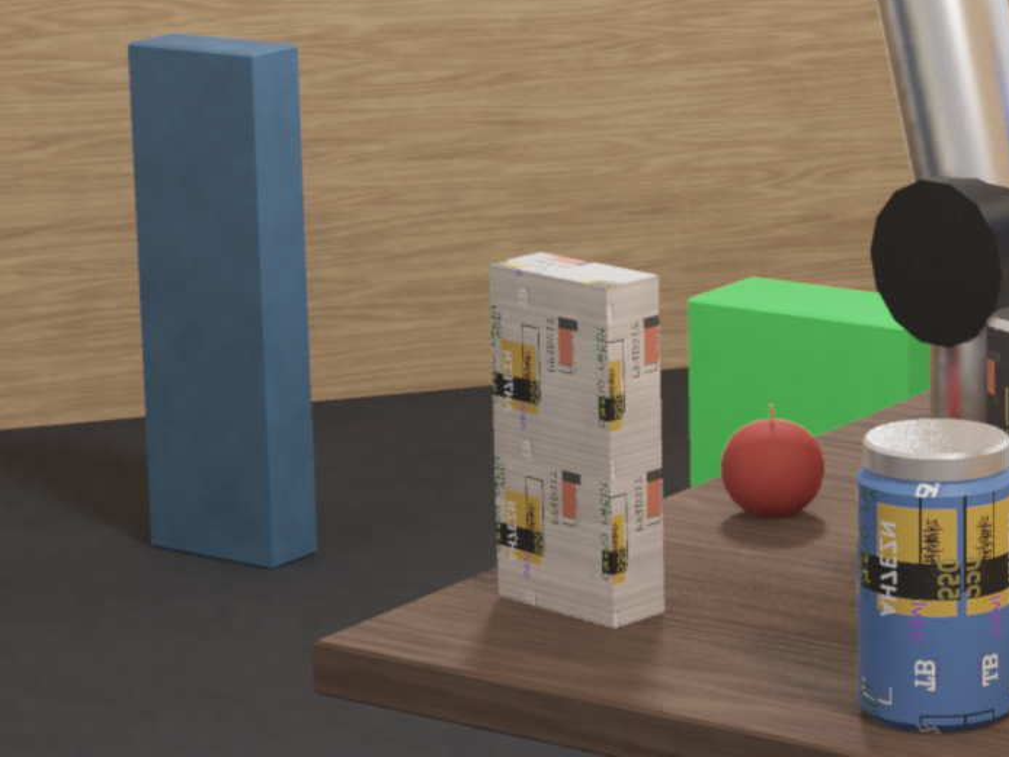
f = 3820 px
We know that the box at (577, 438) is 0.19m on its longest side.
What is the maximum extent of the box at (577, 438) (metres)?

0.19m end to end.

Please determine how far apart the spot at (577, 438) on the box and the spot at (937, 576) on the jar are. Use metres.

0.26m

